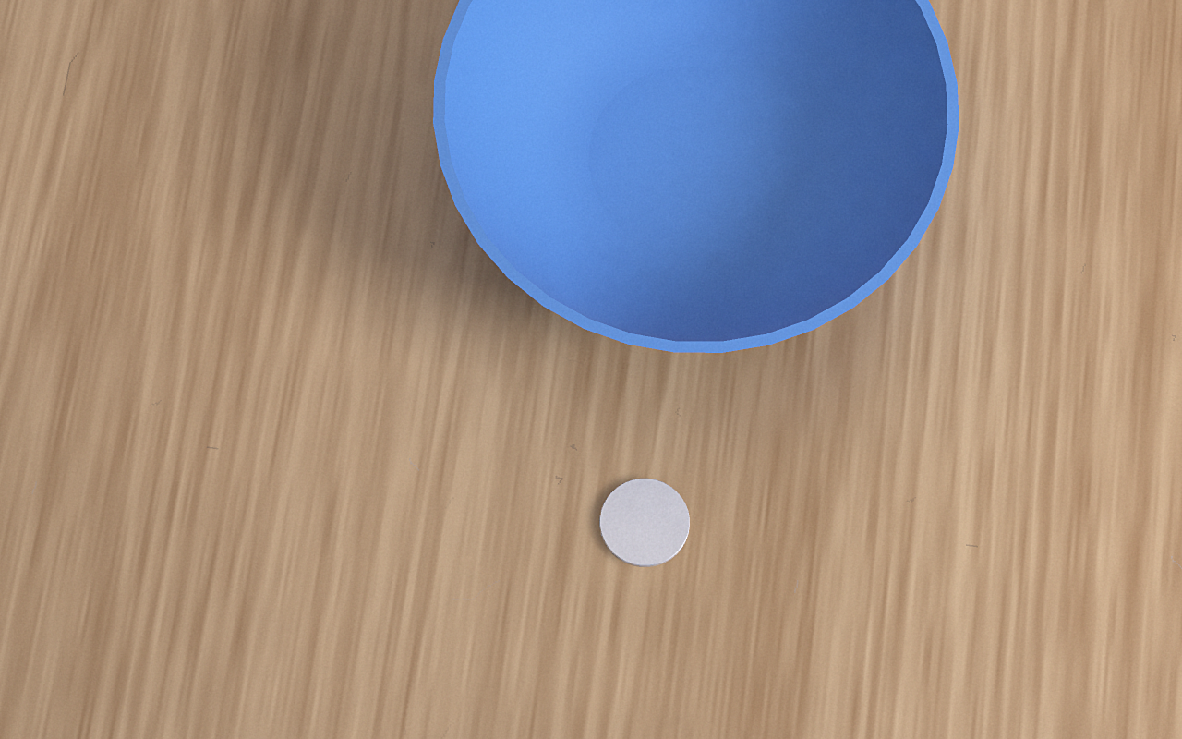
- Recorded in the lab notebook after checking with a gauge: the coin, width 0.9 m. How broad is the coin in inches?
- About 0.9 inches, going by the photo. Is 0.9 m a typo?
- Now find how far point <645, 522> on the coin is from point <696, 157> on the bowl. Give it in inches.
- 4.1 inches
